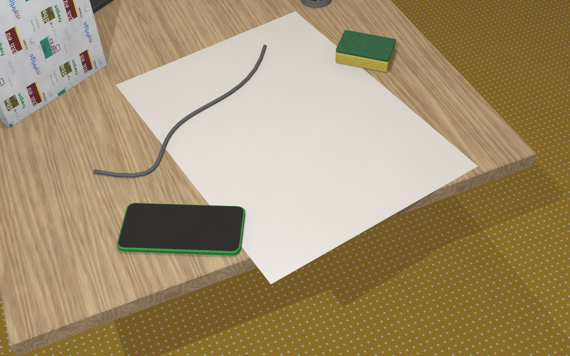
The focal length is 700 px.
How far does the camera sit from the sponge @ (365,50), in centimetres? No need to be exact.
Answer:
111
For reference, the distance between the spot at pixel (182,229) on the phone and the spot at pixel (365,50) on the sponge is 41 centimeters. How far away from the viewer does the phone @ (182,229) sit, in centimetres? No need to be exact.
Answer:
87
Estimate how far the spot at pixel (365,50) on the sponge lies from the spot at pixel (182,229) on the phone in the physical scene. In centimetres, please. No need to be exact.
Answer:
41
